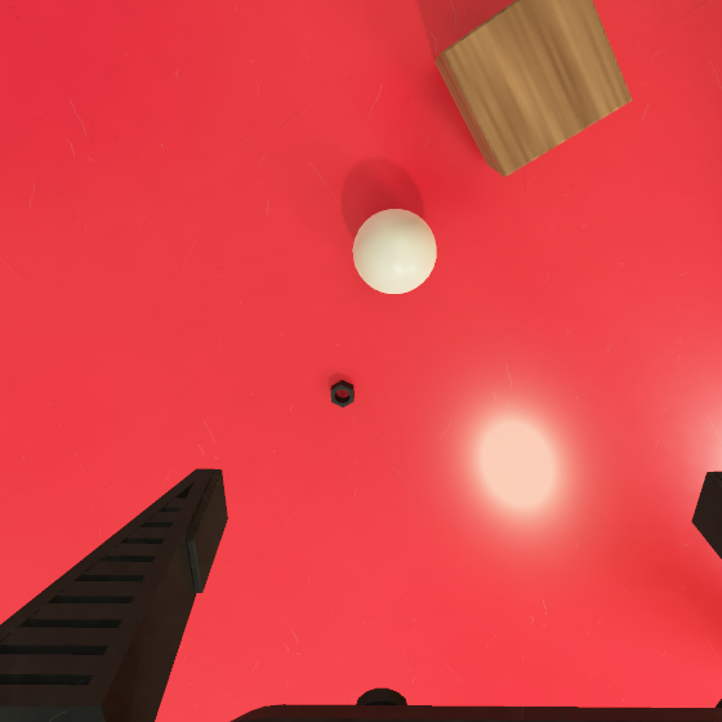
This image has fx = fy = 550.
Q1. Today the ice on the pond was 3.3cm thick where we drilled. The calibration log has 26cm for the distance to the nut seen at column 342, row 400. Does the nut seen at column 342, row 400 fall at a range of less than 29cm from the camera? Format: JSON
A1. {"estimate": true}

